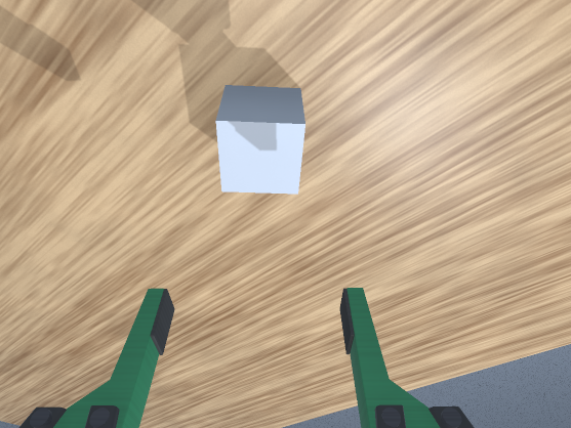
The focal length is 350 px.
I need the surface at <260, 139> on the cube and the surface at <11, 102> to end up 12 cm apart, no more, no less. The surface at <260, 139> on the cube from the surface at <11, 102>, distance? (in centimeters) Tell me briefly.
The distance is about 13.1 cm.
